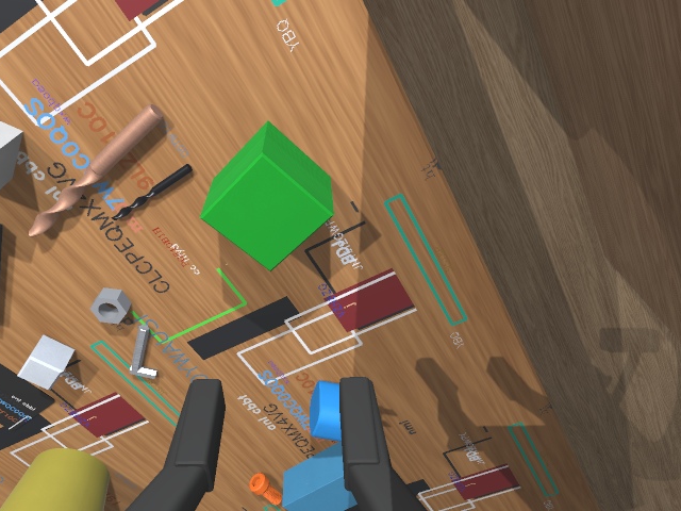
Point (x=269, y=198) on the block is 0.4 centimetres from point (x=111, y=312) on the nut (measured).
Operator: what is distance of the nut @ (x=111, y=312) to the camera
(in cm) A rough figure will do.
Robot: 31 centimetres.
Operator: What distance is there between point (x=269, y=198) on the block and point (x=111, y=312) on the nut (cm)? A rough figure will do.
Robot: That 0.4 centimetres doesn't fit this picture. I'd estimate 15 centimetres.
